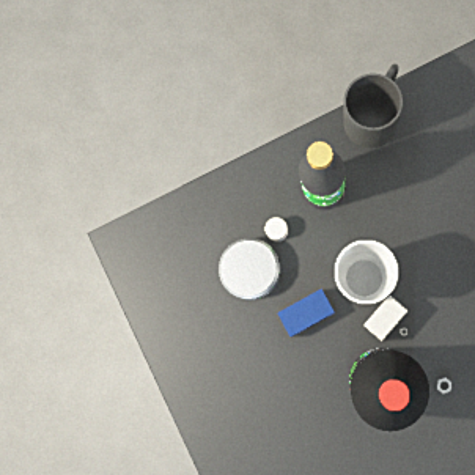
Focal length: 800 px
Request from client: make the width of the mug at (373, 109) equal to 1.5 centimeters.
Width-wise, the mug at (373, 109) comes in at 8.8 centimeters.
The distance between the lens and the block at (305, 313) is 110.2 centimeters.
